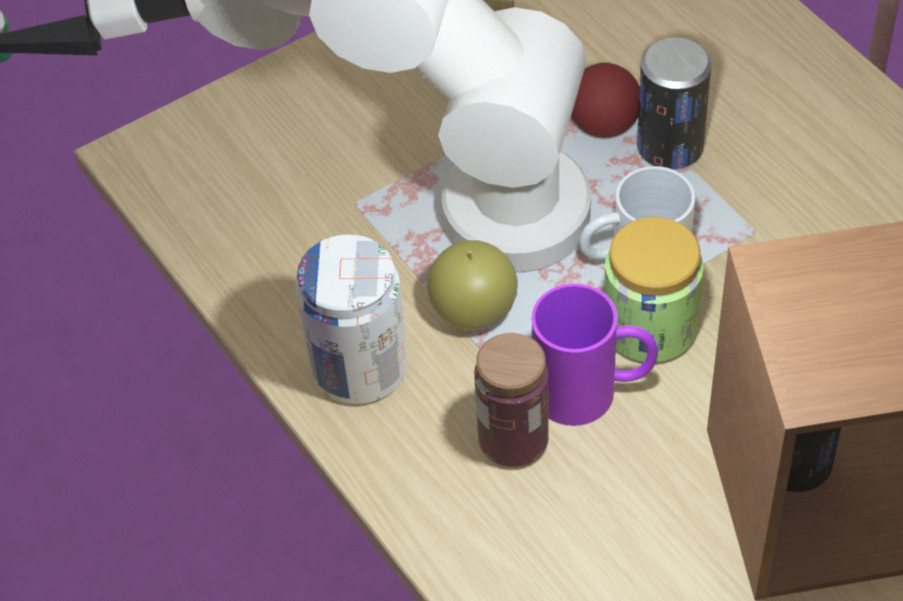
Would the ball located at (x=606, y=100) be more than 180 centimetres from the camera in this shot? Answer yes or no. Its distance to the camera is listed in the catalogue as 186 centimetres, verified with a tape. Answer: yes
